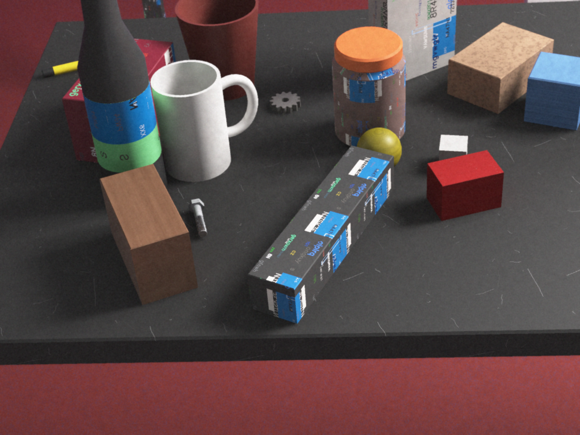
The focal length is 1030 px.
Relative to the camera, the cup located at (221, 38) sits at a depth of 104.7 centimetres.
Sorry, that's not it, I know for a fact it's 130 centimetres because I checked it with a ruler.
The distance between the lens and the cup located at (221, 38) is 130 centimetres.
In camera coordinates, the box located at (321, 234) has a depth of 107.1 centimetres.
